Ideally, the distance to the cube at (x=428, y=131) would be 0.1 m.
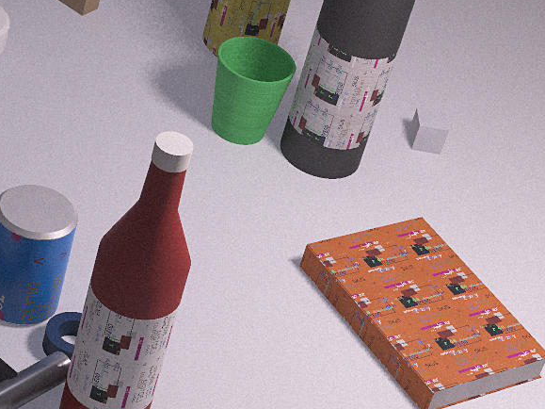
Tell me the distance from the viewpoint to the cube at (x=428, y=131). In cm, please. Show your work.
Physical size ≈ 4.1 cm
Opposite edges: (410, 128), (447, 134)
Size in the image = √((447 - 410)² + (134 - 128)²) = 37 px
Focal length ≈ 1900 px
Depth = focal length × physical size / size in the image = 1900 × 4.1 / 37 = 210.5 cm
